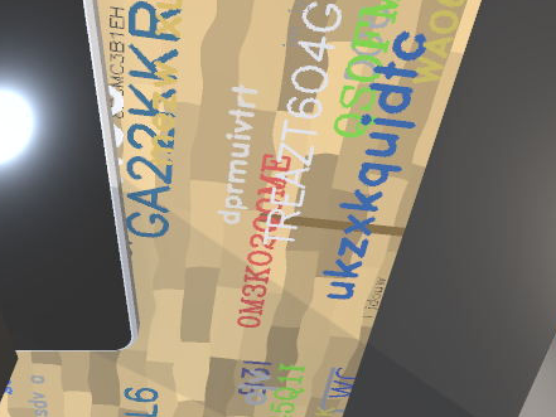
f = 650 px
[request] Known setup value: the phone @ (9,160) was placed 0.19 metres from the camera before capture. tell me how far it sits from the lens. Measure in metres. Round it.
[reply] 0.19 metres
